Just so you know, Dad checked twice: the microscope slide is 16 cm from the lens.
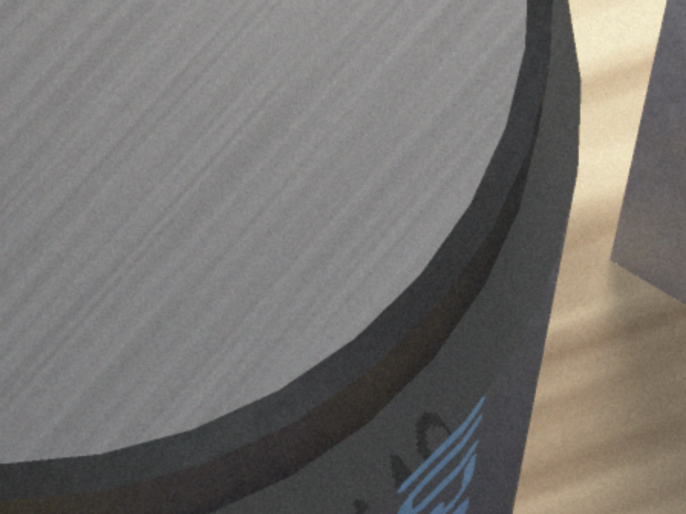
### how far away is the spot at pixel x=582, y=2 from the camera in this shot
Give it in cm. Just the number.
42.8

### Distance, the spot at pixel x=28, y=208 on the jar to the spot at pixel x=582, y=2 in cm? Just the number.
14.8

